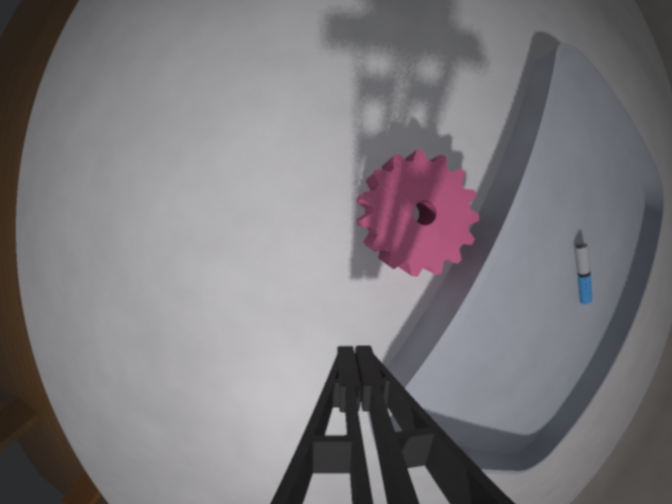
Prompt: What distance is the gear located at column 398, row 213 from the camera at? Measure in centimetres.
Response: 10.7 centimetres

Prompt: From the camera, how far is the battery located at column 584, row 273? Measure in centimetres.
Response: 12.8 centimetres

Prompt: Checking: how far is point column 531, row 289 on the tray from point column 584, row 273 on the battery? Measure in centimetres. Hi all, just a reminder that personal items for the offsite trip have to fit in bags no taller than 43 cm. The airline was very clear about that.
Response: 4.9 centimetres

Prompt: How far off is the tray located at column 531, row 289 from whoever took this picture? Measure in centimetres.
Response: 13.5 centimetres

